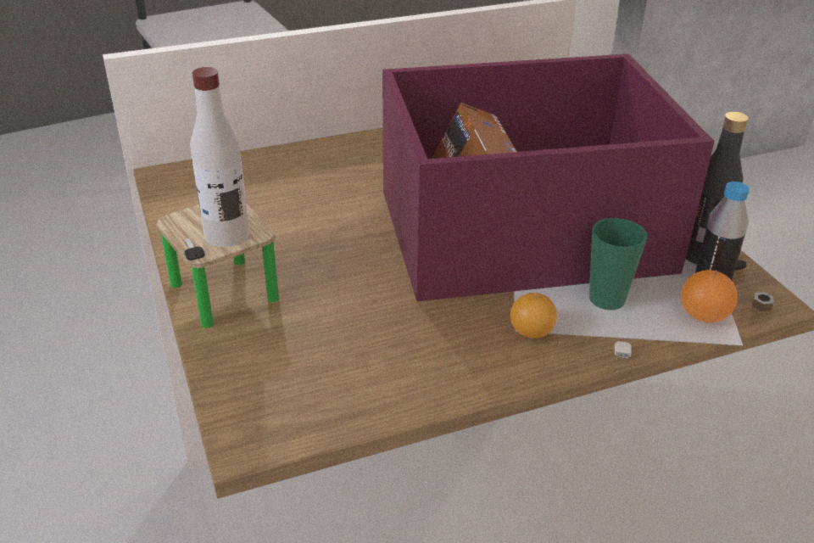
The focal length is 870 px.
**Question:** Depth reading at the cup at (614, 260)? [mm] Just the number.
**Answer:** 1155

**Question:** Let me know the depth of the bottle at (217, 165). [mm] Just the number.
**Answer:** 1067

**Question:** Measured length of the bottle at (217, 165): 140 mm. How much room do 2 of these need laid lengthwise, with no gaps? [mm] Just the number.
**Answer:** 280

